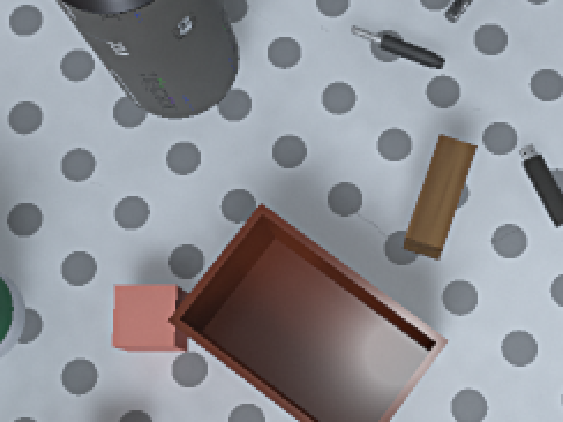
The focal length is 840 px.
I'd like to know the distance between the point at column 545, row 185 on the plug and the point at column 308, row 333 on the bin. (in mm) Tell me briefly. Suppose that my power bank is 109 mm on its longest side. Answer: Around 144 mm.
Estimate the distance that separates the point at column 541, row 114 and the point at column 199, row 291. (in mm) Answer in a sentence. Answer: The distance is about 204 mm.
